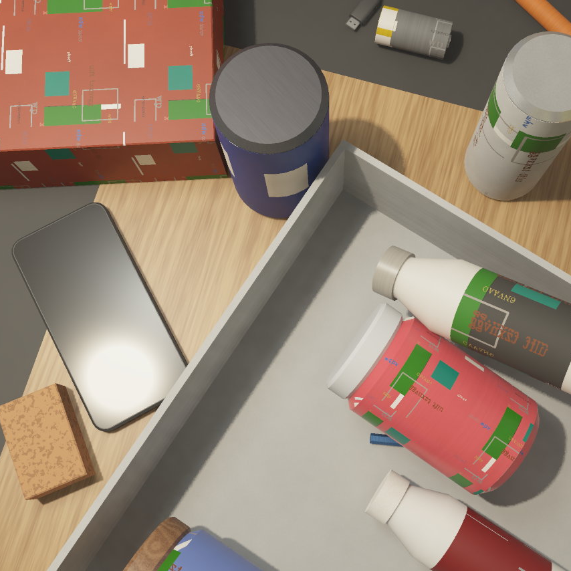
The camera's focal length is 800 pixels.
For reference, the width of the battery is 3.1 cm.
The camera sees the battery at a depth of 69.3 cm.
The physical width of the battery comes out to 3.1 cm.
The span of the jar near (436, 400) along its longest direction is 14.4 cm.
